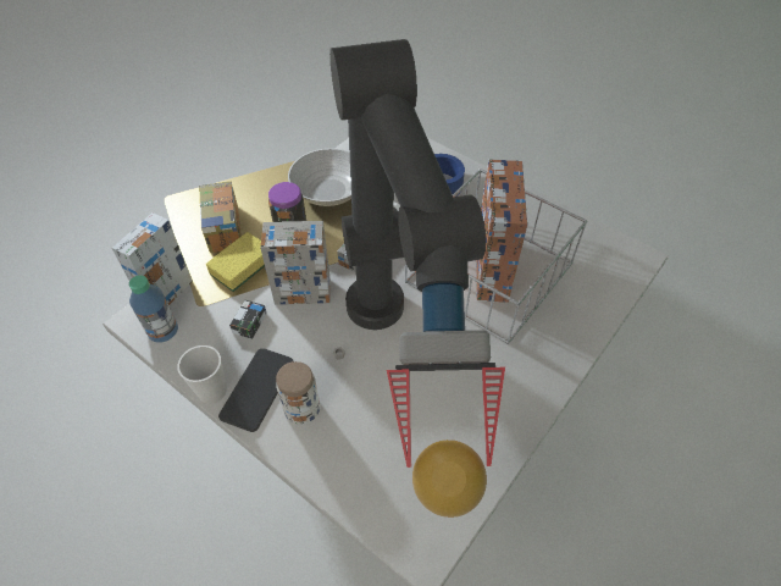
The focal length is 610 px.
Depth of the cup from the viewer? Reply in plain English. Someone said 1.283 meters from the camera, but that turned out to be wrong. It's 1.037 meters away.
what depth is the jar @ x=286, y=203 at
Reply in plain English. Estimated at 1.191 meters.
